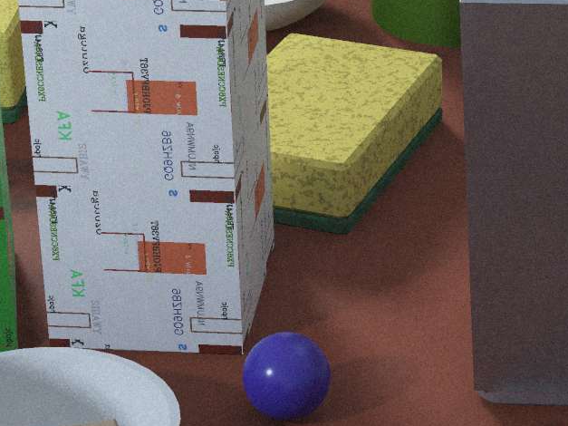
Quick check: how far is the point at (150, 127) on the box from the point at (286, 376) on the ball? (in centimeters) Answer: 9
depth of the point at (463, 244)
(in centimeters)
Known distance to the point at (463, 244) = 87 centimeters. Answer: 87
